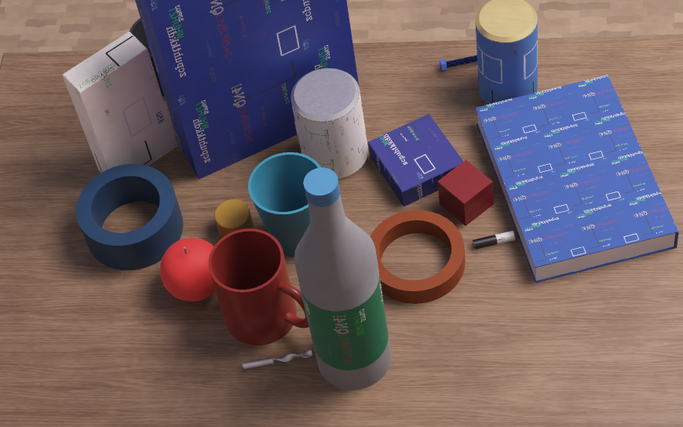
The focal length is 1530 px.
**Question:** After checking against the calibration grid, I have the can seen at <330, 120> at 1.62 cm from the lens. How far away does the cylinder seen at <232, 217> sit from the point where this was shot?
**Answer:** 1.65 meters

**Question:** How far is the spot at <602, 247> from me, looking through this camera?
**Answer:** 1.58 meters

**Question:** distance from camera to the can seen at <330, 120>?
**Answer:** It looks closer to 1.62 meters, so I'd double-check that 1.62 cm.

